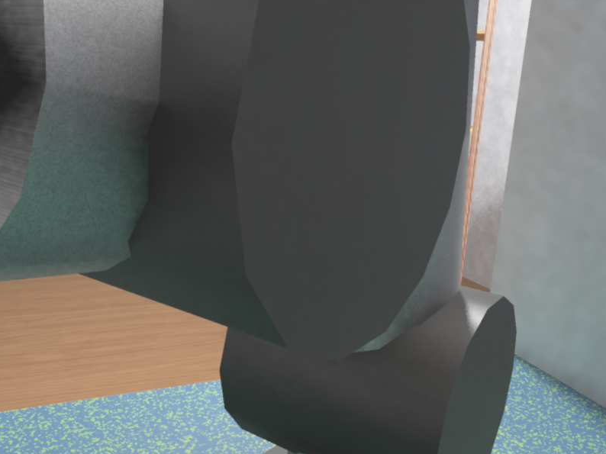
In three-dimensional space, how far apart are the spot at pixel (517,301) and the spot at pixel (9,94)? My estimate is 570 millimeters.
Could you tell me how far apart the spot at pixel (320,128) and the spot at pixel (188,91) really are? Somewhere around 26 millimeters.
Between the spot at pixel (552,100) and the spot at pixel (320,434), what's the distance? Straight line: 404 millimeters.
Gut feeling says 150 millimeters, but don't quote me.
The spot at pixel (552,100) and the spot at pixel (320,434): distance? Looks like 404 millimeters.
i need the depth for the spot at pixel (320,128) It's roughly 114 millimeters from the lens.
